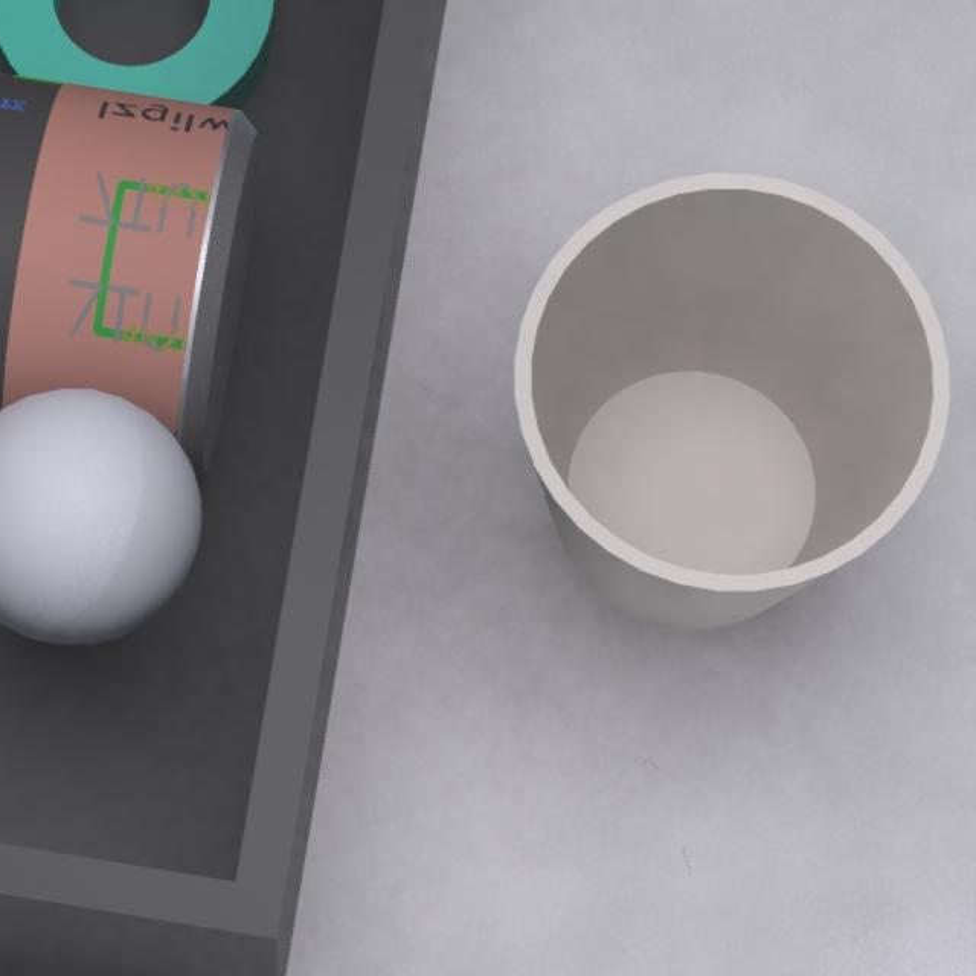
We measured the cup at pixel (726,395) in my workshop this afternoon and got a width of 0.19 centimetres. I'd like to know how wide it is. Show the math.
0.19 centimetres can't be right, so I'll go by the picture.
Depth ≈ 79.7 cm
Opposite edges: (544, 489), (916, 277)
Size in the image = √((916 - 544)² + (489 - 277)²) = 428 px
Focal length ≈ 4390 px
Real size = depth × size in the image / focal length = 79.7 × 428 / 4390 = 7.8 cm
